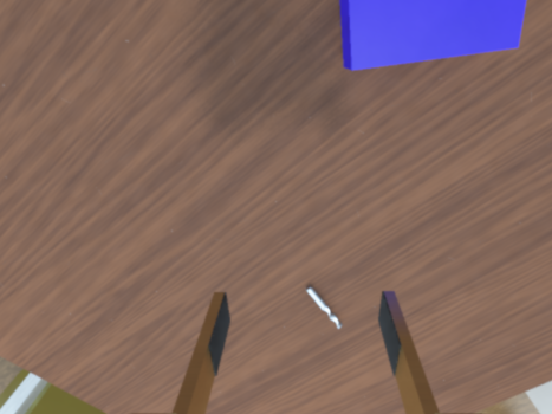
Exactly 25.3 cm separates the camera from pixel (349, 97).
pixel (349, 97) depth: 25.3 cm
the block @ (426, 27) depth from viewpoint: 19.5 cm
